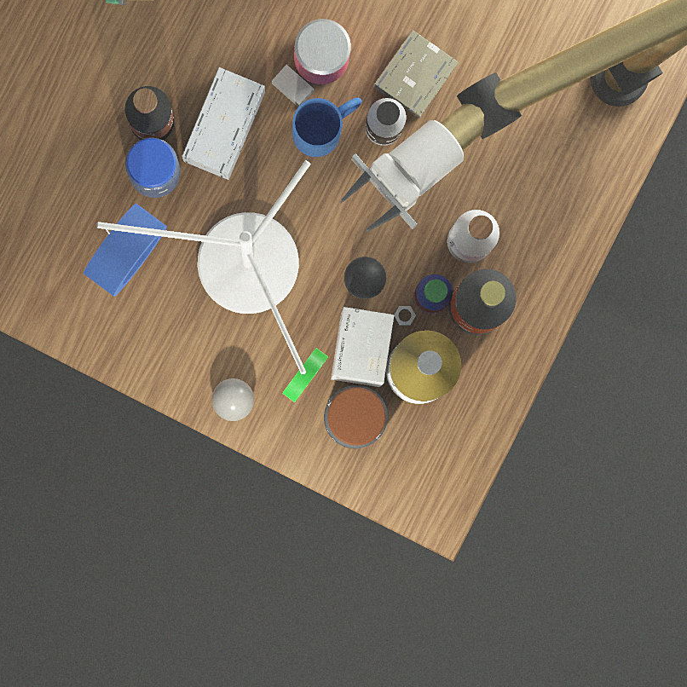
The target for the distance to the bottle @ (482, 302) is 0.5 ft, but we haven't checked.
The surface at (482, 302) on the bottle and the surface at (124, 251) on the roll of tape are 1.5 ft apart.
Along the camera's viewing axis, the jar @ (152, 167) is 13.1 ft out.
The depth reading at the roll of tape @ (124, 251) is 12.6 ft.
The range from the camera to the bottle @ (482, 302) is 12.6 ft.
